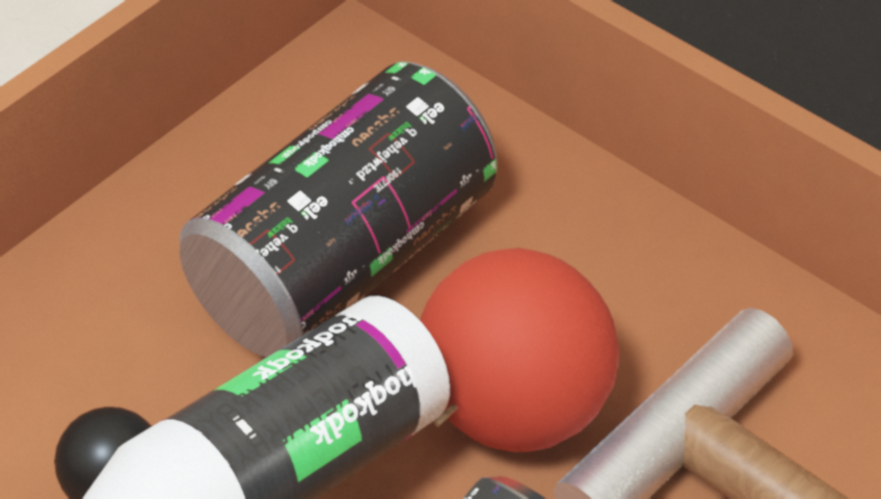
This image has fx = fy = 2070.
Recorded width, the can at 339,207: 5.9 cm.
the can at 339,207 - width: 5.9 cm
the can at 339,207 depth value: 72 cm
